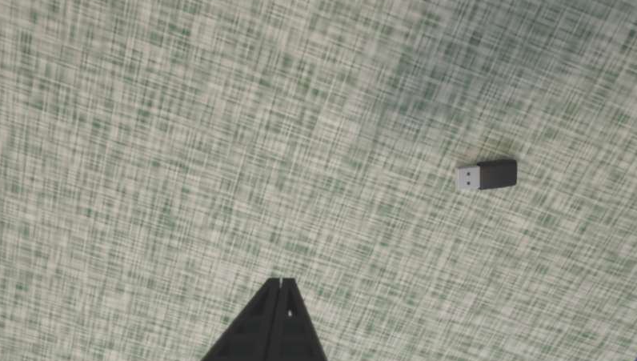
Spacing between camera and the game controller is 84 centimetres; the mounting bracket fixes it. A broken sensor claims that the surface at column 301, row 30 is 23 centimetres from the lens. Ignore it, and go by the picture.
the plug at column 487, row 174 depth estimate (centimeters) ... 18
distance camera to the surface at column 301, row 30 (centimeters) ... 17
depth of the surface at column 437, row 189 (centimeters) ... 19
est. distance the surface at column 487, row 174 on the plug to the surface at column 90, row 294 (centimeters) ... 25
